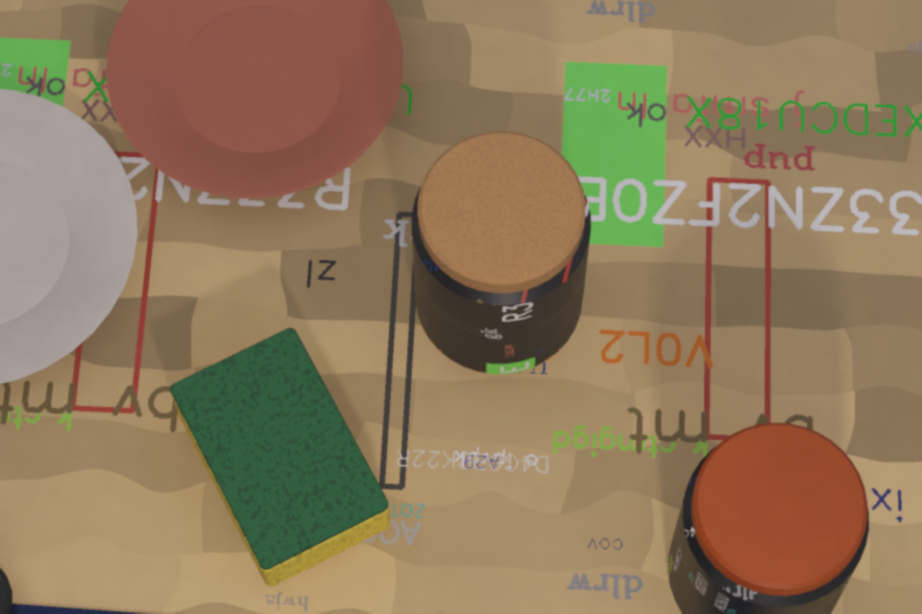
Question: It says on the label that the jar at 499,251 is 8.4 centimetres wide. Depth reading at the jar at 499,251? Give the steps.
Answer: True span ≈ 8.4 cm, as given
Edge pixels: (413, 252), (588, 252)
Apparent span = 588 − 413 = 175 px
Focal length ≈ 2430 px
Distance from the camera = focal length × true span ÷ apparent span = 2430 × 8.4 ÷ 175 = 116.6 cm
